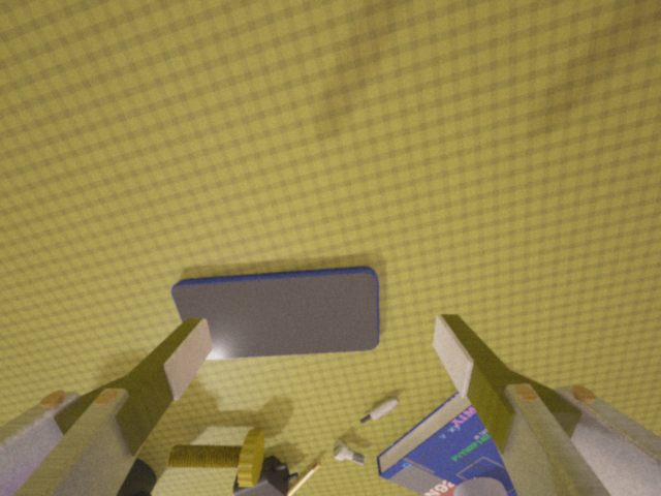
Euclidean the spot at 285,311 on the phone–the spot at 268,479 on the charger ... 0.18 meters.
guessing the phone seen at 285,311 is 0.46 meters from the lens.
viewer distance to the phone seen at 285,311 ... 0.171 meters.
